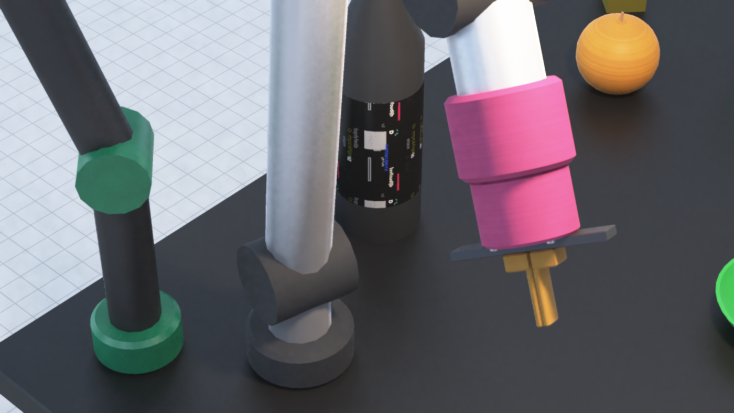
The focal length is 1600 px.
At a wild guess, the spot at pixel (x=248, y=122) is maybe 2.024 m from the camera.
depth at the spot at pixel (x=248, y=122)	2.78 m
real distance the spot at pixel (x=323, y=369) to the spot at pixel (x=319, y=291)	0.073 m
